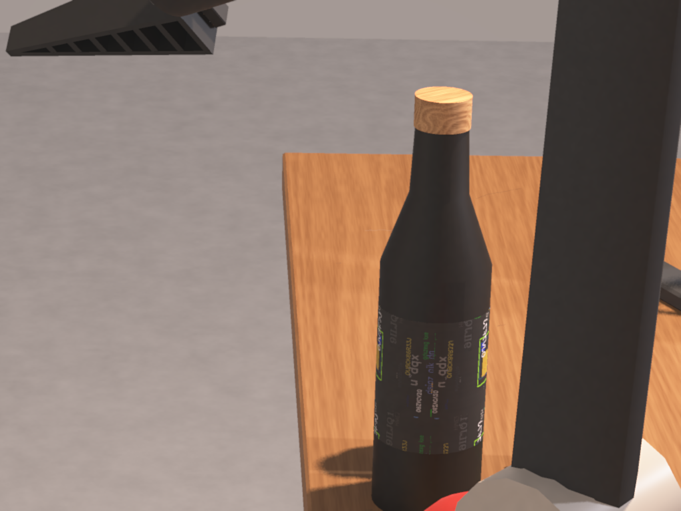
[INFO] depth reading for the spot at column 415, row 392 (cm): 134
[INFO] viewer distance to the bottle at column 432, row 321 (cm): 132
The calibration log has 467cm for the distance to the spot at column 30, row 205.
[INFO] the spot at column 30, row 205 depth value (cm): 467
